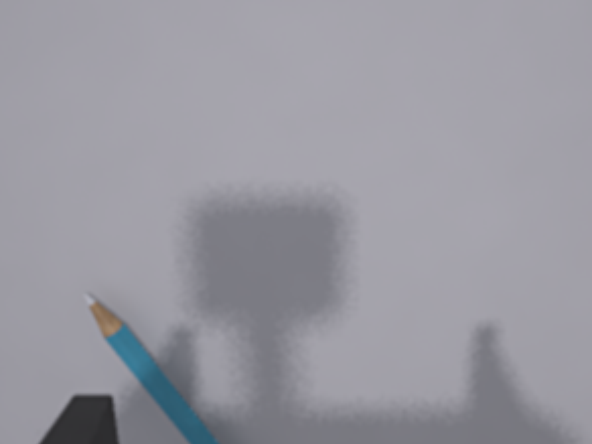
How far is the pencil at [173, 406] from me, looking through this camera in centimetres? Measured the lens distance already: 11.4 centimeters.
11.4
